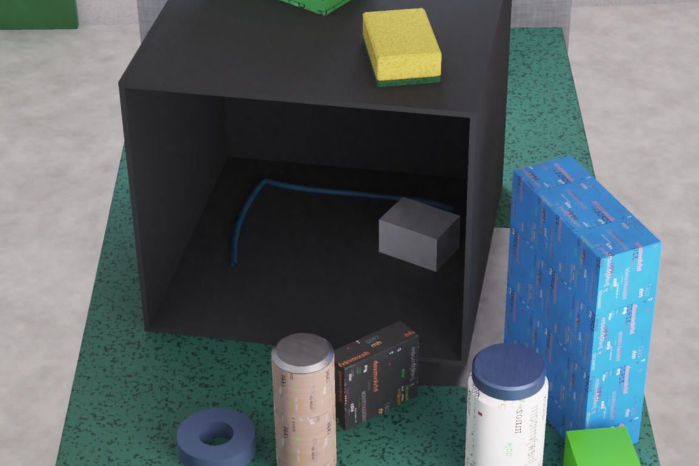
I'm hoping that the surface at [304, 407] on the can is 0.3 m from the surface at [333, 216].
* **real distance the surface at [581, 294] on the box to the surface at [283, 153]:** 0.6 m
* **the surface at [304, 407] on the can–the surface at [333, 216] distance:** 0.4 m
